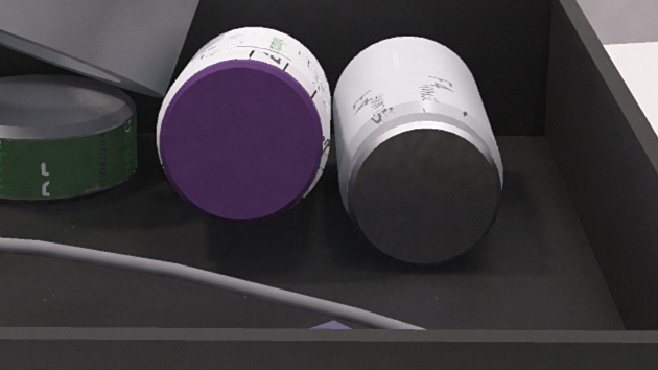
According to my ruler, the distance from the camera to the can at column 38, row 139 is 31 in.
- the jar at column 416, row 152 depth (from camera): 28.3 in.
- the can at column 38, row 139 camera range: 31 in.
